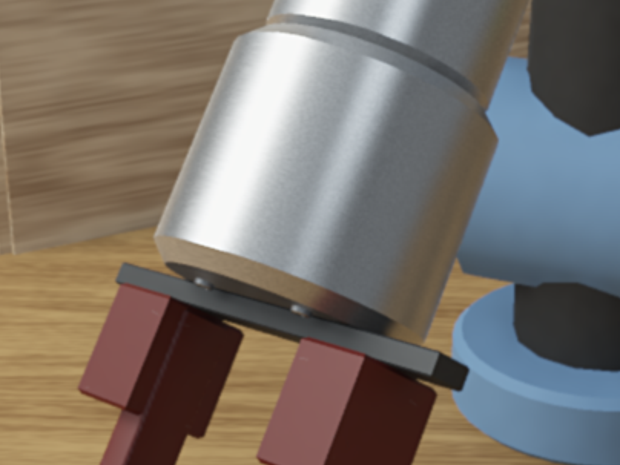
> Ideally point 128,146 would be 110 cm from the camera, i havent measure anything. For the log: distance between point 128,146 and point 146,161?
roughly 1.6 cm
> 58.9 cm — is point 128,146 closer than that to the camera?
no
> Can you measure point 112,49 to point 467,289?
roughly 24.1 cm
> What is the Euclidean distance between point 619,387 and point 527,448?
roughly 4.9 cm
